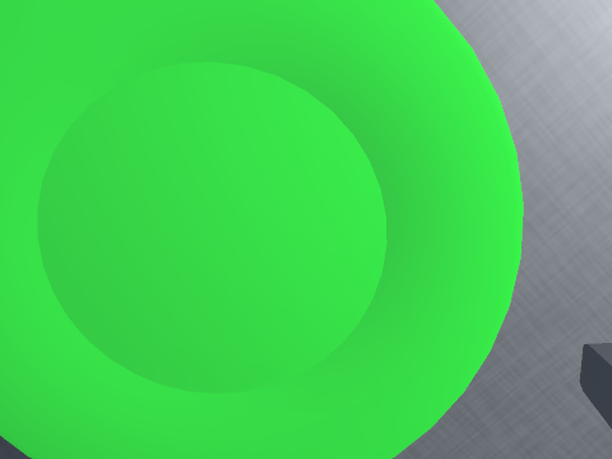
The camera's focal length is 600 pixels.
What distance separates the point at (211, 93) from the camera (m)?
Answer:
Close to 0.213 meters.
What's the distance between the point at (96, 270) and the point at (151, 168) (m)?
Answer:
That's roughly 0.046 meters.
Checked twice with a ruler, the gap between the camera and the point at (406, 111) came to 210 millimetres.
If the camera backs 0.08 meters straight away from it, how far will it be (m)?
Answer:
Going by the figure you gave, it's 0.29 meters.
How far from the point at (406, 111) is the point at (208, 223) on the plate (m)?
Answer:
0.084 meters
